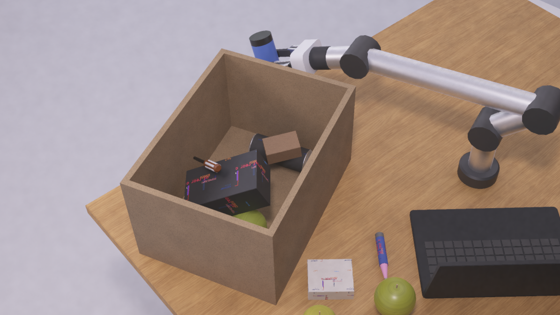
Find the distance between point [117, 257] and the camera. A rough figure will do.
2.3 m.
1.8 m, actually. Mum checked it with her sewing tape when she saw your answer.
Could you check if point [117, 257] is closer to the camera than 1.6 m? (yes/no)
No.
